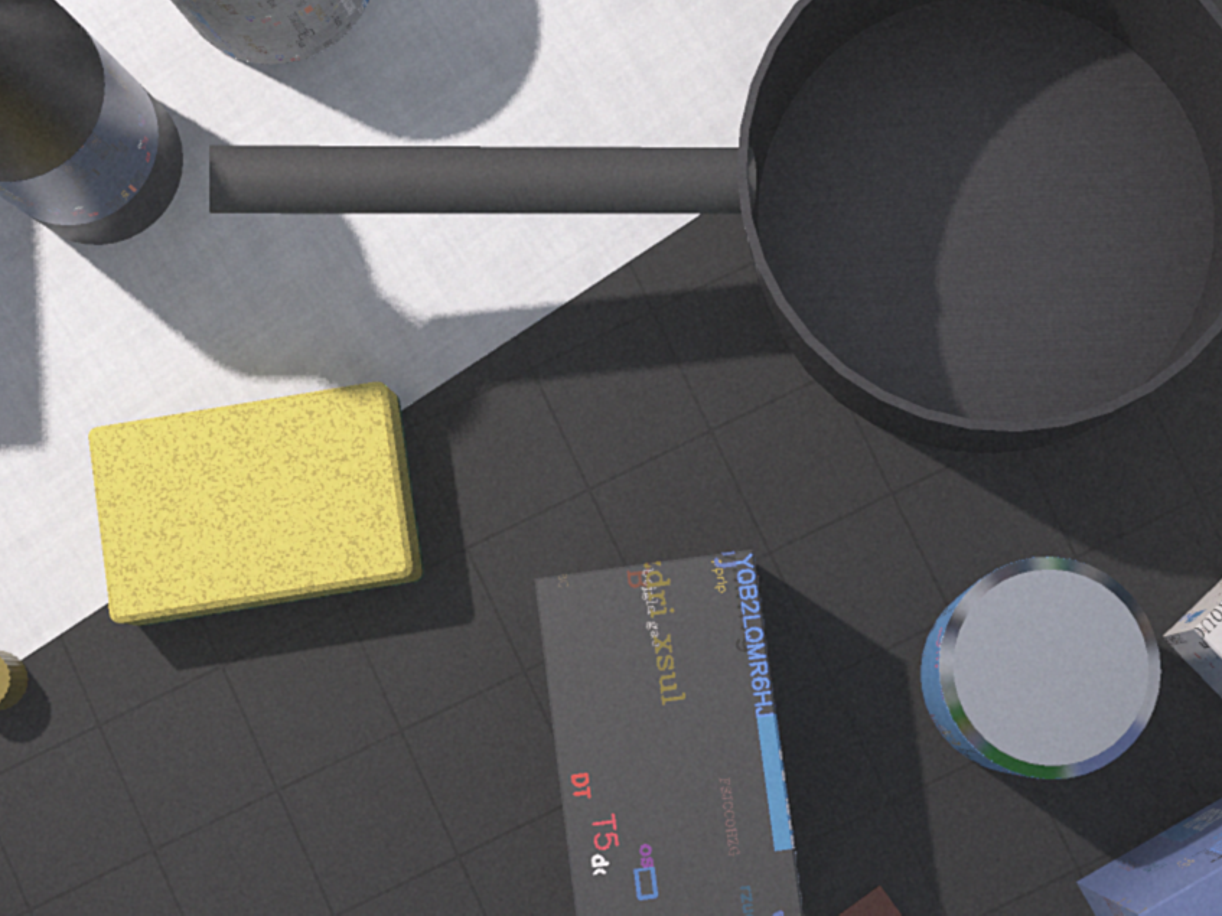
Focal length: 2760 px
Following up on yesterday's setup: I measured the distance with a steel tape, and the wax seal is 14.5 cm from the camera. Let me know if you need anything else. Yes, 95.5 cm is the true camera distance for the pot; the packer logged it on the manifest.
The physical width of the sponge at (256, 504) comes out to 6.8 cm.
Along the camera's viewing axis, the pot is 95.5 cm out.
